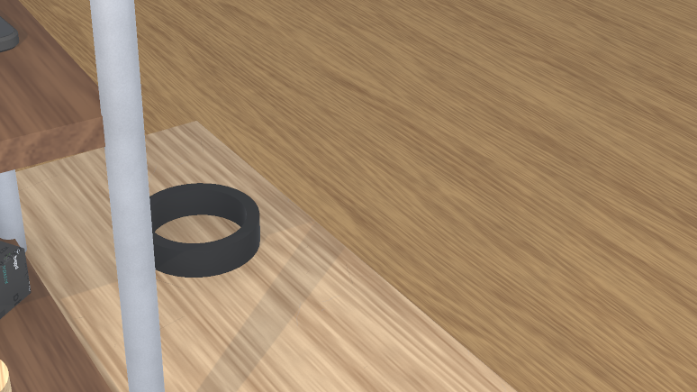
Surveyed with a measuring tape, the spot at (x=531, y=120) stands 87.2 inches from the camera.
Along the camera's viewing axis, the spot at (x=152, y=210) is 31 inches out.
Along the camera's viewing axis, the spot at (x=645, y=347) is 64.4 inches out.
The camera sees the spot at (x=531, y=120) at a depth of 87.2 inches.
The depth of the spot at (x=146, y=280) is 20.6 inches.
